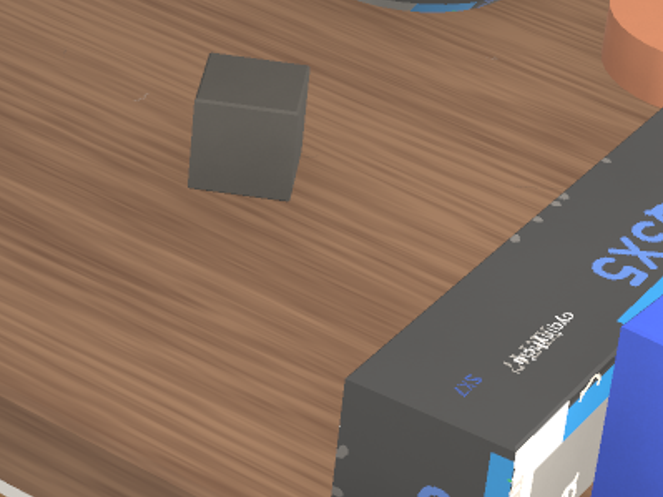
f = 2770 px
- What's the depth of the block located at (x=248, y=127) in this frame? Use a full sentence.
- The block located at (x=248, y=127) has a depth from the camera of 30.8 inches.
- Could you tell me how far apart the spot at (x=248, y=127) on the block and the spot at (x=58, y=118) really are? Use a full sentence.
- The direct distance between the spot at (x=248, y=127) on the block and the spot at (x=58, y=118) works out to 2.8 inches.
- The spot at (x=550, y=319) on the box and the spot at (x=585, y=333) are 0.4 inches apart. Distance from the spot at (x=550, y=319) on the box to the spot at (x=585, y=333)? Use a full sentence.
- From the spot at (x=550, y=319) on the box to the spot at (x=585, y=333) it is 0.4 inches.
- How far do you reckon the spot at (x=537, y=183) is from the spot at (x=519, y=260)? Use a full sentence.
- As the crow flies, the spot at (x=537, y=183) to the spot at (x=519, y=260) is 4.9 inches.
